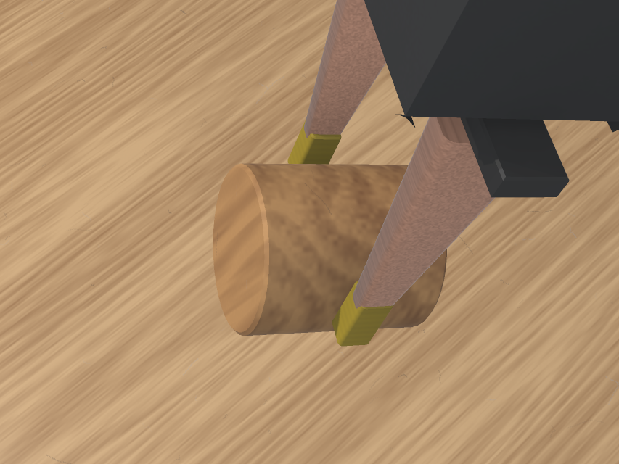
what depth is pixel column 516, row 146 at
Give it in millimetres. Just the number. 204
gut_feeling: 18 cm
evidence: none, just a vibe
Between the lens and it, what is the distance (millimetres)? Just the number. 204
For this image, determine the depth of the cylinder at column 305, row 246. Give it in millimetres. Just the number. 268
